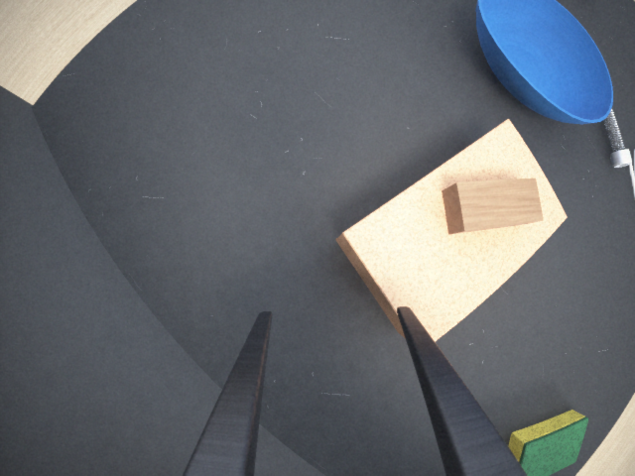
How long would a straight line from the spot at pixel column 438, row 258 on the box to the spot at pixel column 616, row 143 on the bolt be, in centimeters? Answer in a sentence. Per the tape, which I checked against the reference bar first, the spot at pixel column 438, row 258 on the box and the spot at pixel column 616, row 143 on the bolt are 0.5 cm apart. It looks closer to 33.2 cm, so I'd double-check that 0.5 cm.
